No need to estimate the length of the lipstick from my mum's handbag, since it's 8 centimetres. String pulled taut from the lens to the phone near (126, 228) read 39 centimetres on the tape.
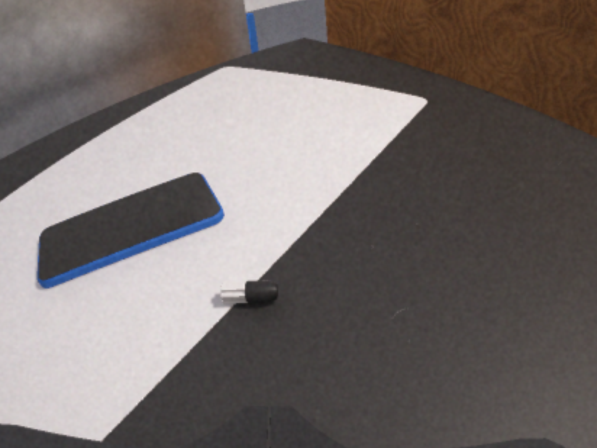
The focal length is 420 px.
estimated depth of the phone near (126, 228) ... 39 centimetres.
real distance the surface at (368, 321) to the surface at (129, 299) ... 20 centimetres.
